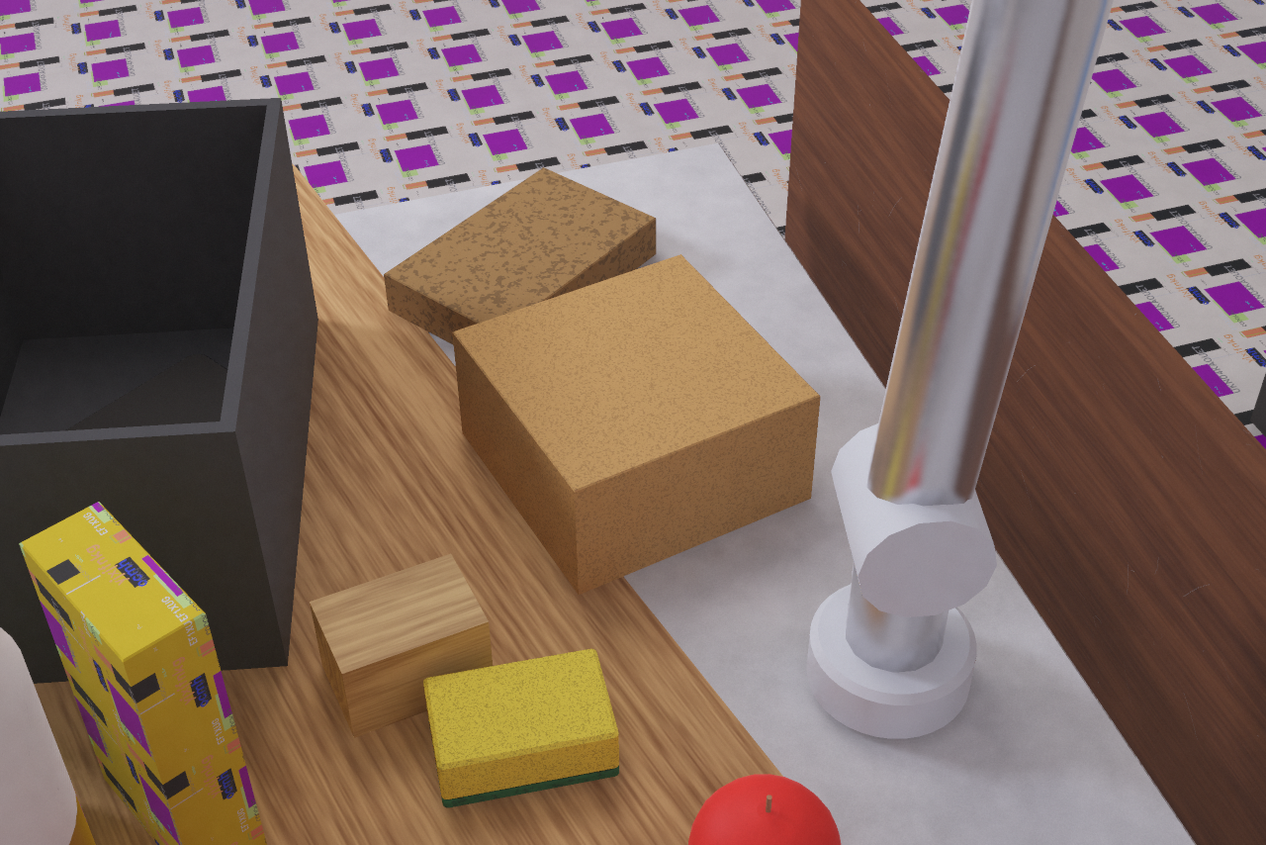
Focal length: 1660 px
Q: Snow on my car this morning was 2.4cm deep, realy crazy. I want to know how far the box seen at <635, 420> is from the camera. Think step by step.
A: Real size ≈ 18.4 cm
Opposite edges: (492, 473), (778, 354)
Size in the image = sqrt((778 - 492)^2 + (473 - 354)^2) = 310 px
Distance = focal length * real size / size in the image = 1660 * 18.4 / 310 = 98.5 cm
